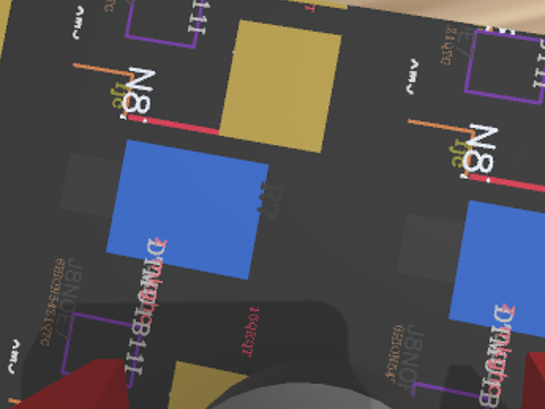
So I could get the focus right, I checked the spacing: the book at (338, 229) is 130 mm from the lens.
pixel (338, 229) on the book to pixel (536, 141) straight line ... 32 mm
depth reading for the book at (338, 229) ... 130 mm
